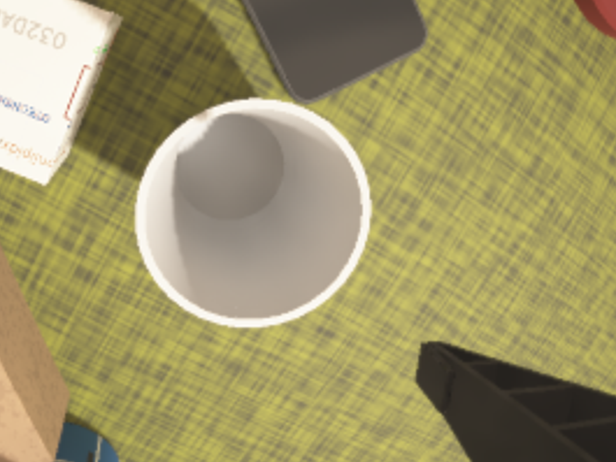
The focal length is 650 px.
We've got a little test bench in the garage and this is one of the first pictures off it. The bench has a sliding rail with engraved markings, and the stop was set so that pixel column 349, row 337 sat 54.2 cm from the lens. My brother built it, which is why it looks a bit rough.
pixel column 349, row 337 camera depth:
54.2 cm
